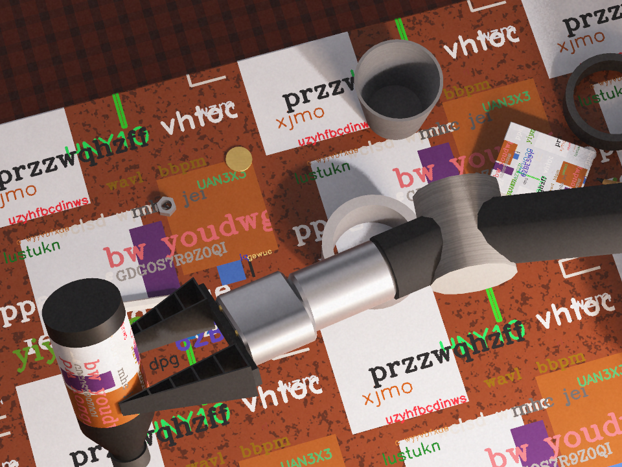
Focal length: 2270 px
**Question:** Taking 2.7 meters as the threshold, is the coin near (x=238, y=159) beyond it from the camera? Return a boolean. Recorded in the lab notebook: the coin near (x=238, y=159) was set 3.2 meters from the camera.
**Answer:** True

